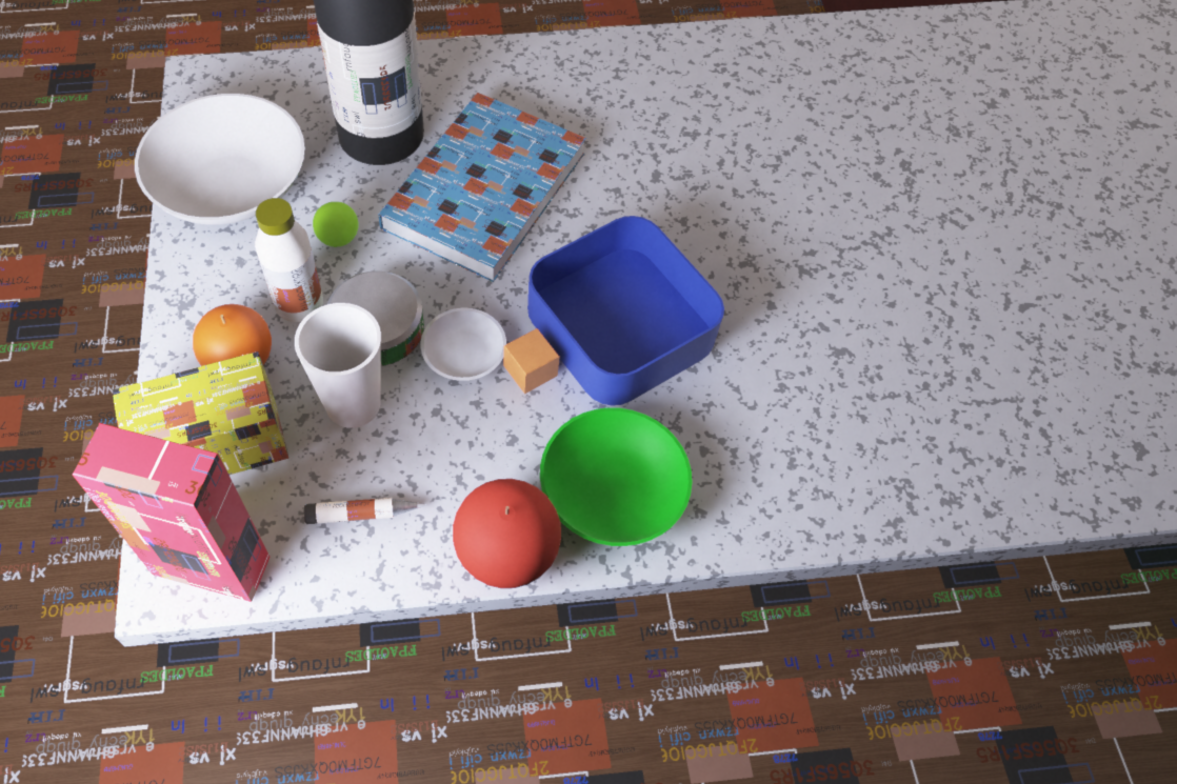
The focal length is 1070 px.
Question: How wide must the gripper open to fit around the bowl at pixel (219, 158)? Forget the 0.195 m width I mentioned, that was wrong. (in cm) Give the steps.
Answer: Depth ≈ 103.5 cm
Opposite edges: (135, 159), (302, 159)
Size in pixels = 302 − 135 = 167 px
Actual size = depth × size in pixels / focal length = 103.5 × 167 / 1070 = 16.2 cm
